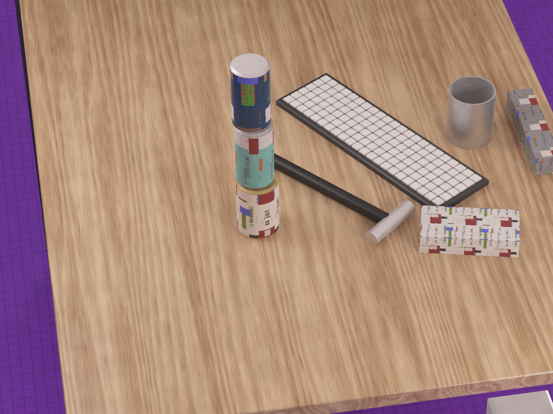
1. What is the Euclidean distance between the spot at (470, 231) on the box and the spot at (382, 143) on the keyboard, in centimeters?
31 cm
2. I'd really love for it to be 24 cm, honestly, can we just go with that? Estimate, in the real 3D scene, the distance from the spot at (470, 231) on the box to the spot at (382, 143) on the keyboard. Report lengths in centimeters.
31 cm
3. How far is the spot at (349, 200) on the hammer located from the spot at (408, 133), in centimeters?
23 cm
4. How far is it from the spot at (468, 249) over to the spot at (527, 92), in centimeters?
43 cm
